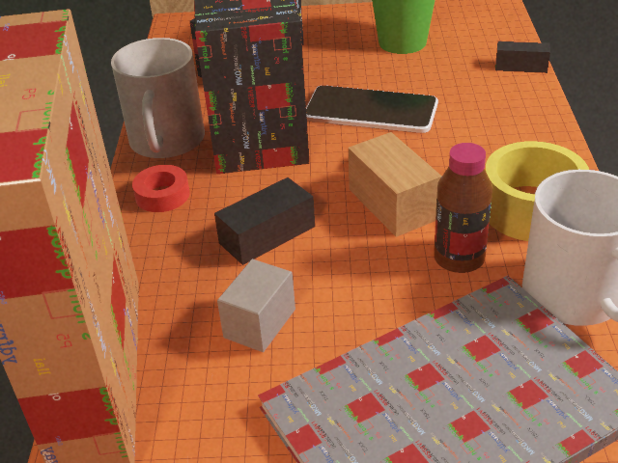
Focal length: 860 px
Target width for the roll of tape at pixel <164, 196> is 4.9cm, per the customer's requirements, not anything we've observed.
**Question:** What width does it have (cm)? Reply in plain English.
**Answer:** It's about 5.5cm across.

